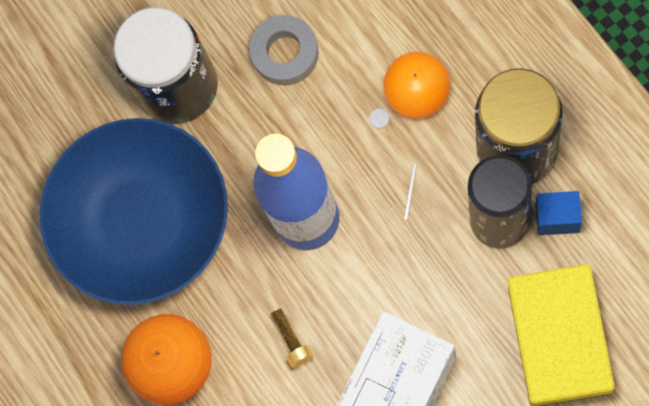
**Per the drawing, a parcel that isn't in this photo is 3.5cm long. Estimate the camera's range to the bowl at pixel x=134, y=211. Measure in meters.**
1.56

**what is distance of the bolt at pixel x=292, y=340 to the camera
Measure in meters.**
1.51

